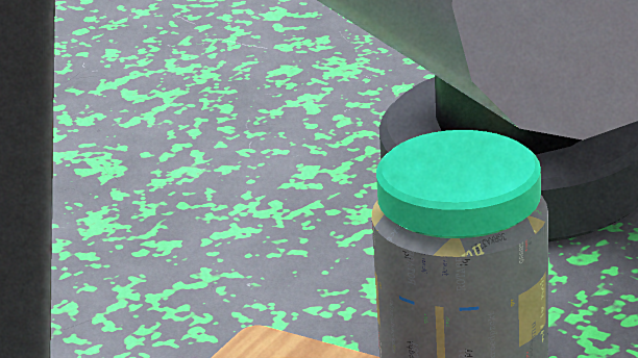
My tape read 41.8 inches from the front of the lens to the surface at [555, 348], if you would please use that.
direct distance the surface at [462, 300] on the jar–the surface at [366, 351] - 7.6 inches
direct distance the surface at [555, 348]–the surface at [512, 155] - 7.6 inches
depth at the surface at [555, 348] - 41.8 inches
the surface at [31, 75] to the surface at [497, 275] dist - 19.4 inches
